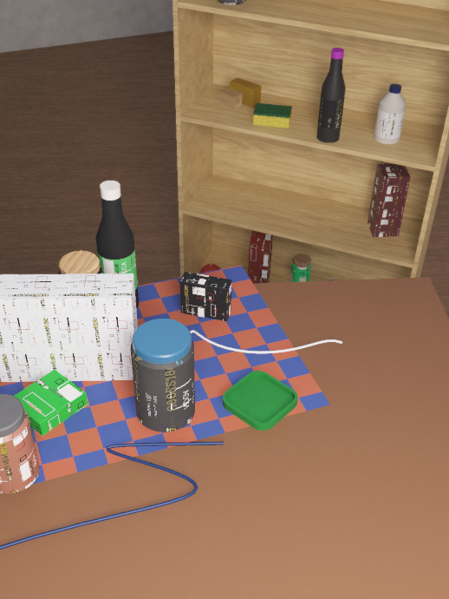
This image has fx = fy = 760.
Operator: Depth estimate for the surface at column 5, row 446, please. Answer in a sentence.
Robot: Its depth is about 0.928 meters.
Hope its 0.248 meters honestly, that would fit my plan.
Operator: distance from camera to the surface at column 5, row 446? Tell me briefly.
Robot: About 0.928 meters from the camera.
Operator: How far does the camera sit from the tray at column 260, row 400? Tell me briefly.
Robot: 1.126 meters, roughly.
